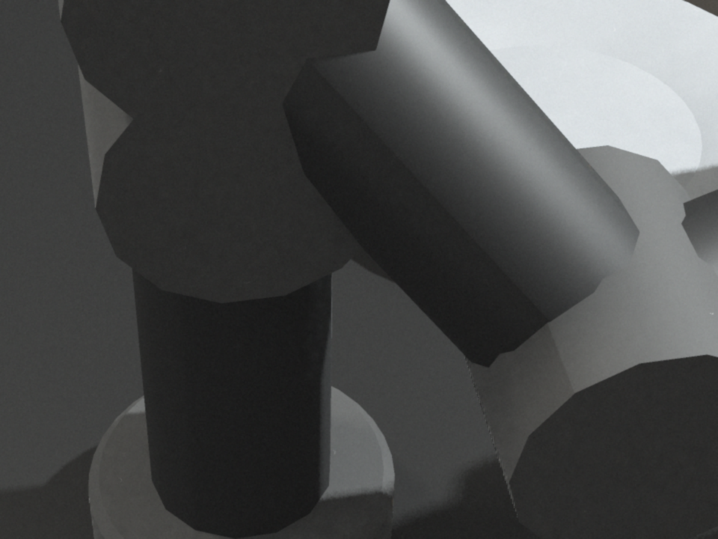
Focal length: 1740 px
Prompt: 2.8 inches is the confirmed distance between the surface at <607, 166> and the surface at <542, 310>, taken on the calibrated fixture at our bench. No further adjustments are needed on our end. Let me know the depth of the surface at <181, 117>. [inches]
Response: 20.5 inches

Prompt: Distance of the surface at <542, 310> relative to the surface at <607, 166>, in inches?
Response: 2.8 inches

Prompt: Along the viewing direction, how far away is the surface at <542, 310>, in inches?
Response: 21.6 inches

